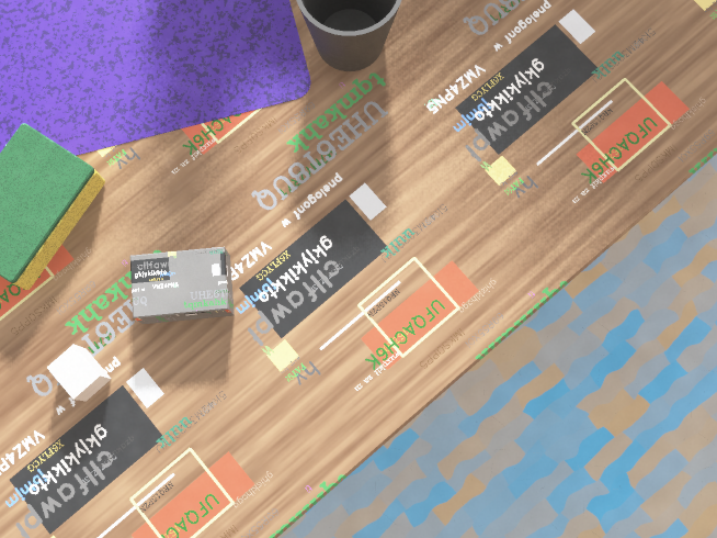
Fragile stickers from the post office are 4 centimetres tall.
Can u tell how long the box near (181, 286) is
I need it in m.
0.065 m
